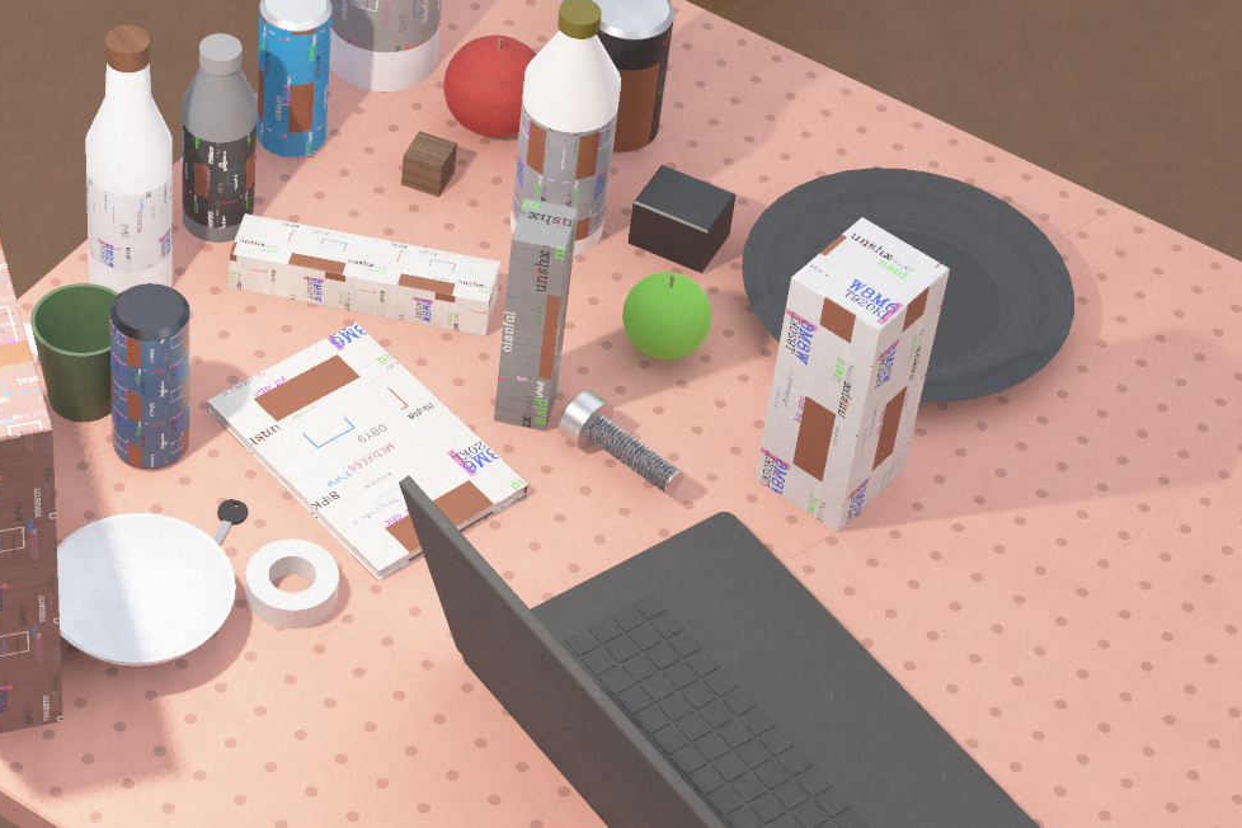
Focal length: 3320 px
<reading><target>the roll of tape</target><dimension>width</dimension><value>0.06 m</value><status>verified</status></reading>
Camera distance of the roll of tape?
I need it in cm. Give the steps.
Actual size = 6.0 cm (given)
Edge pixels: (245, 584), (337, 584)
Size in the image = 337 − 245 = 92 px
Distance = focal length × actual size ÷ size in the image = 3320 × 6.0 ÷ 92 = 216.5 cm
